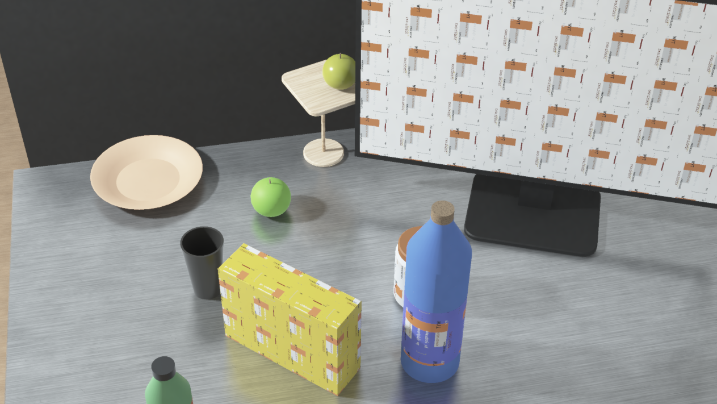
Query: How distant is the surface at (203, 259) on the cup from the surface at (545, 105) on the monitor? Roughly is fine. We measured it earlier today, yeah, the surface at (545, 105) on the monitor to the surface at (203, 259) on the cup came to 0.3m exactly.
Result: 0.3m
